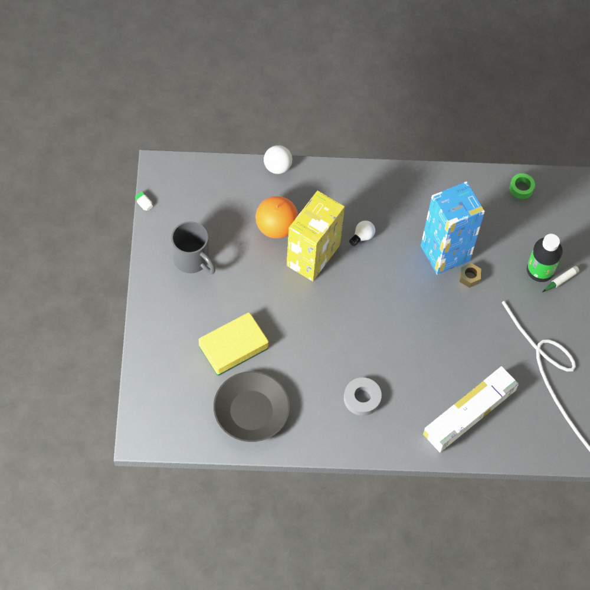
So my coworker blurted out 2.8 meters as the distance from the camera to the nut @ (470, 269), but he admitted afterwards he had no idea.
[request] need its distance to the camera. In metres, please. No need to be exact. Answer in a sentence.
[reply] The nut @ (470, 269) has a depth from the camera of 2.9 meters.
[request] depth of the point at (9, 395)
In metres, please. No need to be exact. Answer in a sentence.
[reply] The point at (9, 395) has a depth from the camera of 3.8 meters.
